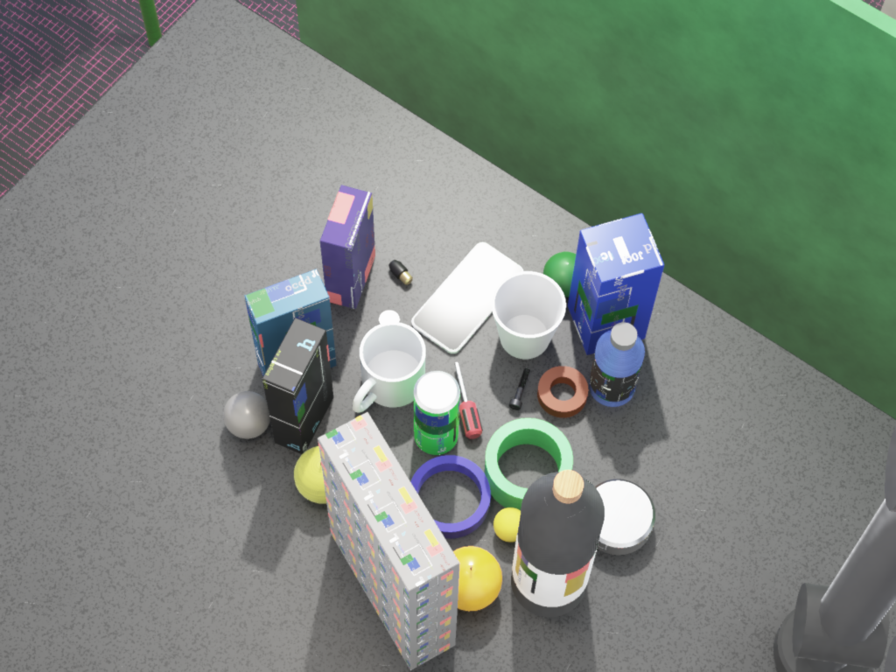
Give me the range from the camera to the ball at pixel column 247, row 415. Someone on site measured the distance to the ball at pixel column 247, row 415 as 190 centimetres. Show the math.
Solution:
Distance from the camera ≈ 190.0 cm (your figure)
No estimate is needed, so the answer is 190.0 cm.
